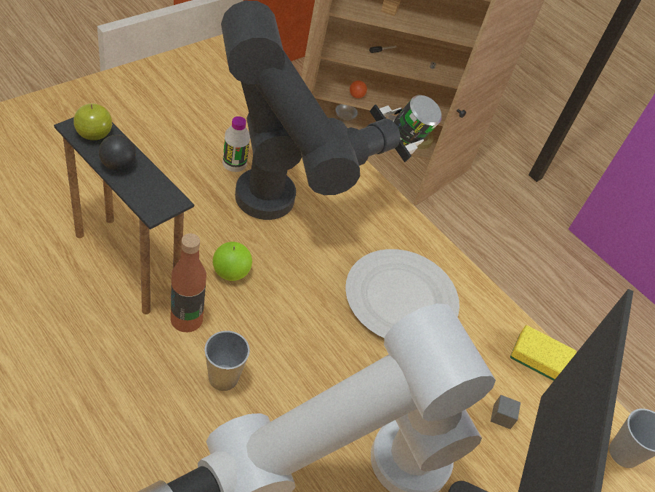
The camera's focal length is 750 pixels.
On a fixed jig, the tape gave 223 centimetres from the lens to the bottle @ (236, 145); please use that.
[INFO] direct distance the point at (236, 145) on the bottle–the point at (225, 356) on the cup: 69 centimetres.
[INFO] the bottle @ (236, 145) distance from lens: 223 centimetres.
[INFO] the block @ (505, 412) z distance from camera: 187 centimetres.
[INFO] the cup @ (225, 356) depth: 185 centimetres.
